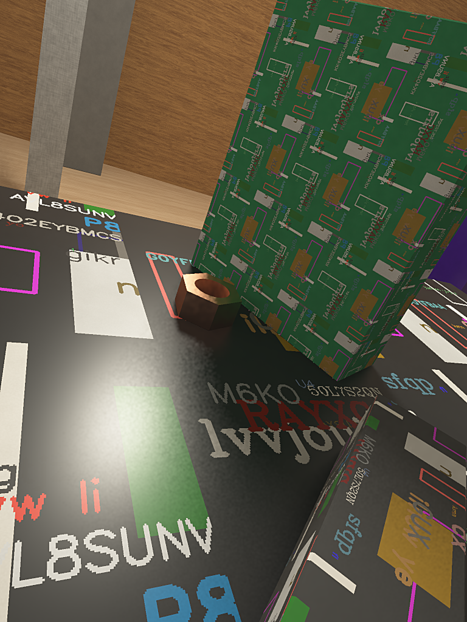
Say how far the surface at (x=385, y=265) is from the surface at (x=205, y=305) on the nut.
11.1 cm
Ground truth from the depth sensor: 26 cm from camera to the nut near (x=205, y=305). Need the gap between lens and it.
26 cm
